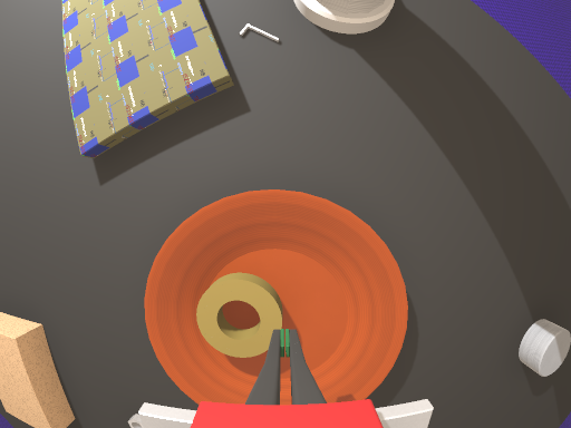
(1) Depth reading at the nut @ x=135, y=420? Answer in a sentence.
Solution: Relative to the camera, the nut @ x=135, y=420 sits at a depth of 220mm.
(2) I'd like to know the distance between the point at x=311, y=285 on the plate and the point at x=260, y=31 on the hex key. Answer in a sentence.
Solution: The 3D distance between the point at x=311, y=285 on the plate and the point at x=260, y=31 on the hex key comes to 210mm.
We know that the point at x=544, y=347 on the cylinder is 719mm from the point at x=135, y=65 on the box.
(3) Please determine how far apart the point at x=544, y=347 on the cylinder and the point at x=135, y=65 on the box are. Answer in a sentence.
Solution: Going straight from the point at x=544, y=347 on the cylinder to the point at x=135, y=65 on the box covers 719mm.
